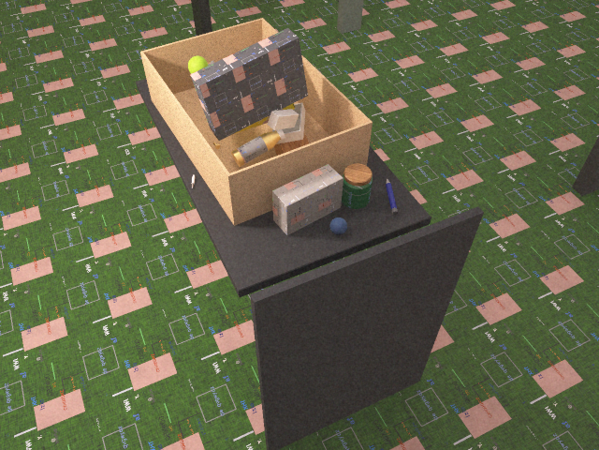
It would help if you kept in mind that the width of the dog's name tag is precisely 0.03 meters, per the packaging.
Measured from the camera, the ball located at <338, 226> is 1.33 meters away.
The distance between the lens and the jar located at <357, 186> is 1.36 meters.
